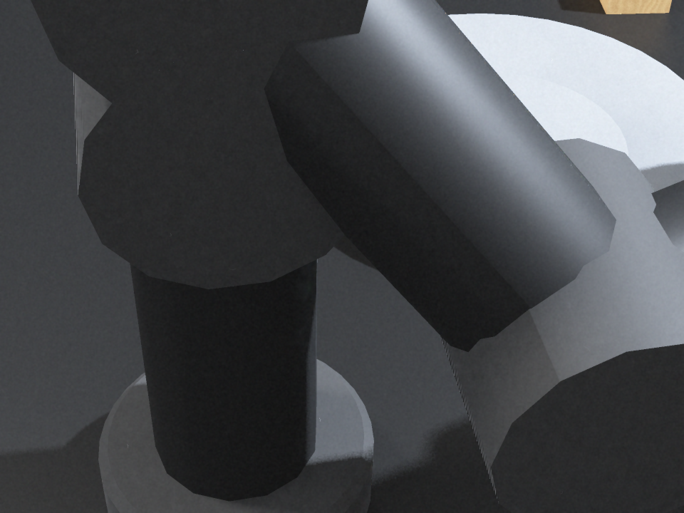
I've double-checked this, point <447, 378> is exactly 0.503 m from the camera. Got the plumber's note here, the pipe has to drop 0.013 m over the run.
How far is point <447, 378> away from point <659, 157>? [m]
0.187
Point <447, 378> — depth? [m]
0.503
